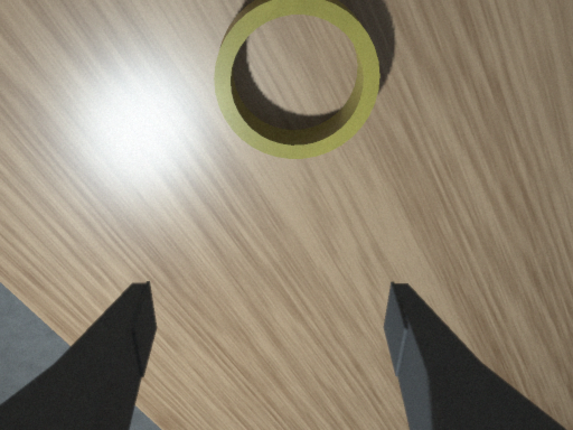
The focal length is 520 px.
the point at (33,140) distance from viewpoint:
33.4 centimeters.
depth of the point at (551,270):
40.5 centimeters.
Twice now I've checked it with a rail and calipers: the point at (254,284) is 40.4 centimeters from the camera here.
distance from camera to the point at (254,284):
40.4 centimeters.
